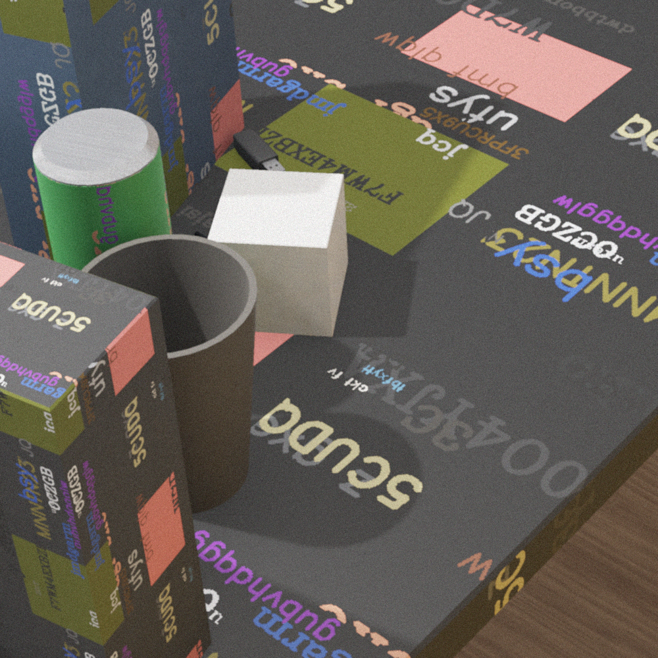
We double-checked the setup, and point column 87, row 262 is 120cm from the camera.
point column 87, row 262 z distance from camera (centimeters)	120
